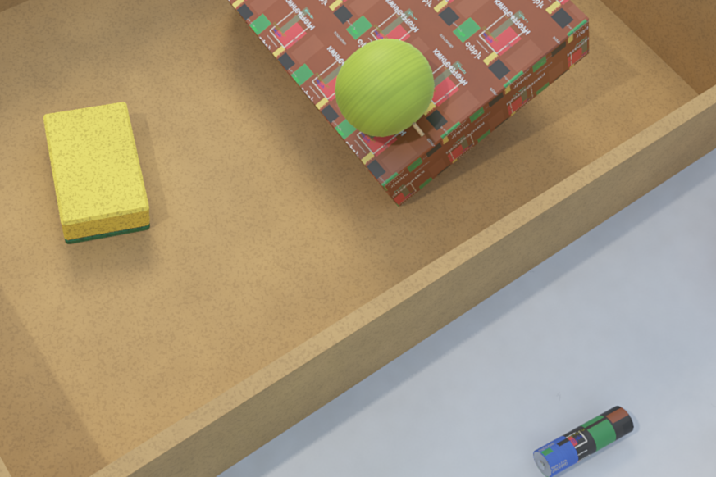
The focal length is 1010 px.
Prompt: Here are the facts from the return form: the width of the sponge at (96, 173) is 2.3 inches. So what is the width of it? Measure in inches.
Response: The true width of the sponge at (96, 173) is 2.3 inches.

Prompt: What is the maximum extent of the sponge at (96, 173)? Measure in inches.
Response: Along its longest axis, the sponge at (96, 173) measures 3.7 inches.

